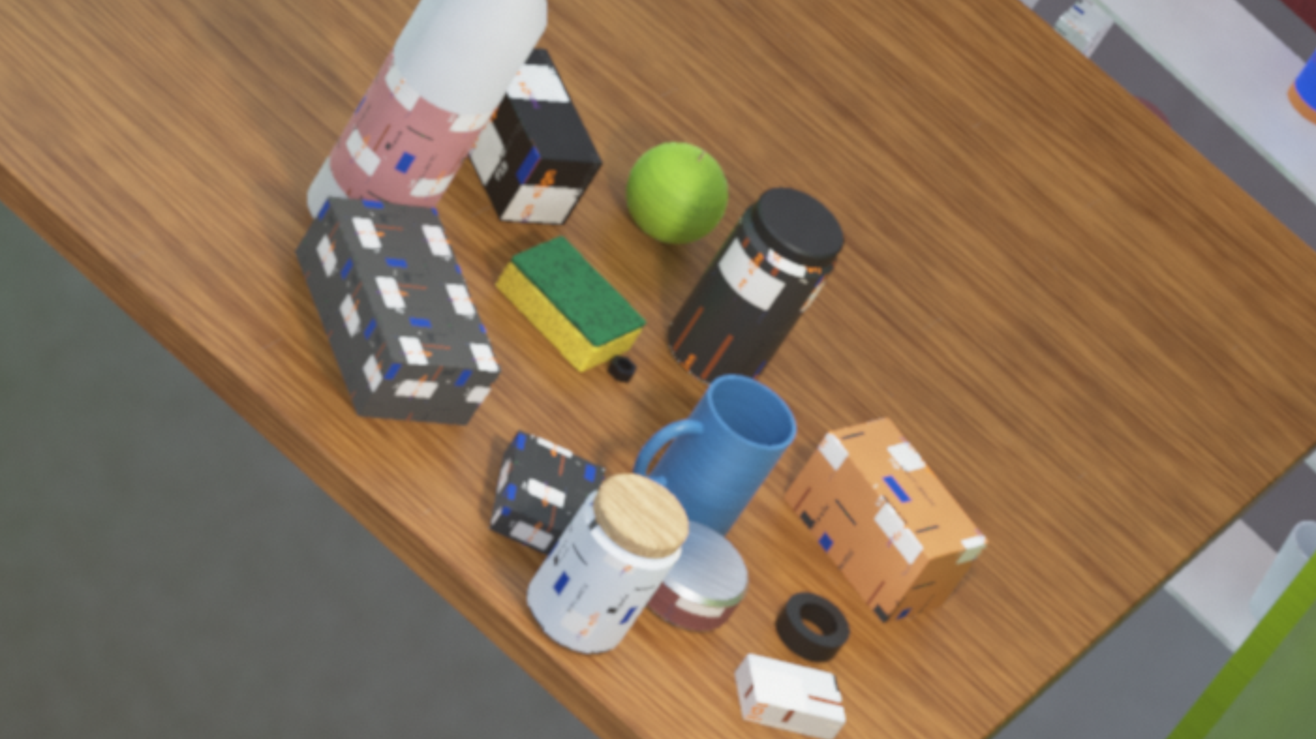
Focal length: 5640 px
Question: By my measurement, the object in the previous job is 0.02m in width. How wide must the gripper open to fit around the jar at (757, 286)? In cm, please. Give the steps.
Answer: Distance ≈ 427.6 cm
Edges: (712, 259), (798, 317)
Size in pixels = sqrt((798 - 712)^2 + (317 - 259)^2) = 104 px
Real size = distance * size in pixels / focal length = 427.6 * 104 / 5640 = 7.9 cm
